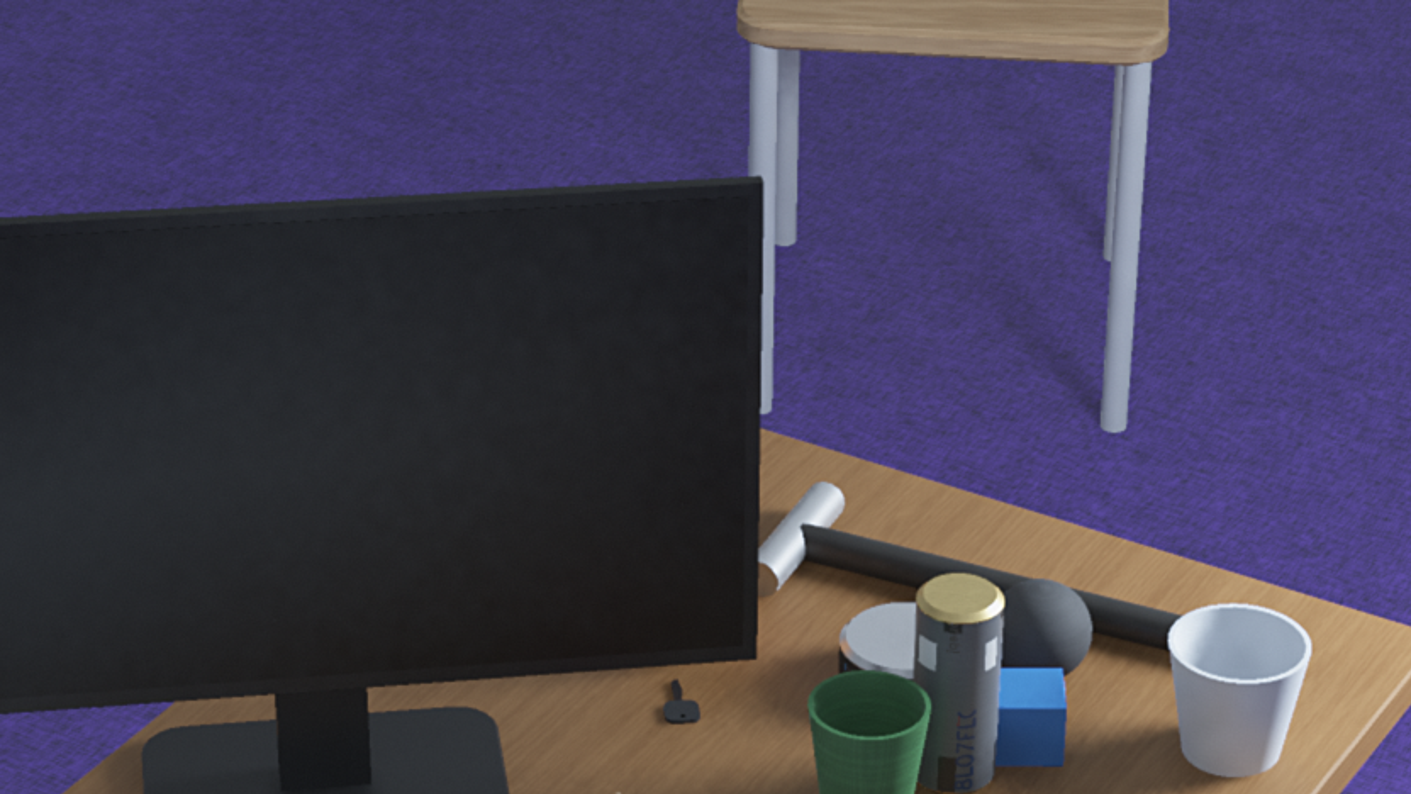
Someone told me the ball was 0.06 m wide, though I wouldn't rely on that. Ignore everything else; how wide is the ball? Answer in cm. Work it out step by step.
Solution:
Distance from the camera ≈ 273.2 cm
Opposite edges: (1003, 626), (1092, 628)
Apparent size = √((1092 − 1003)² + (628 − 626)²) = 89 px
Focal length ≈ 4320 px
Actual size = distance from the camera × apparent size ÷ focal length = 273.2 × 89 ÷ 4320 = 5.6 cm
